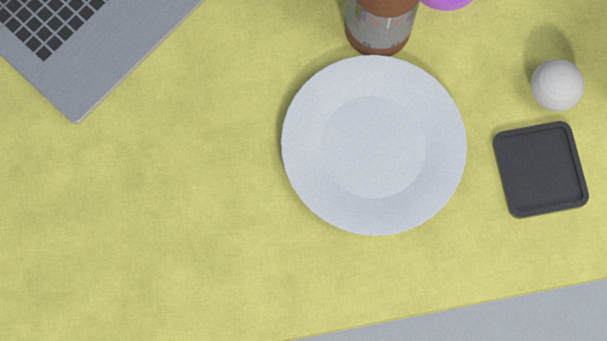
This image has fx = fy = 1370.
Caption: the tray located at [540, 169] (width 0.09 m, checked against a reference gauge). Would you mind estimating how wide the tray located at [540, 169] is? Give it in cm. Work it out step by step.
Real size ≈ 9.0 cm (as stated)
So the width is 9.0 cm.
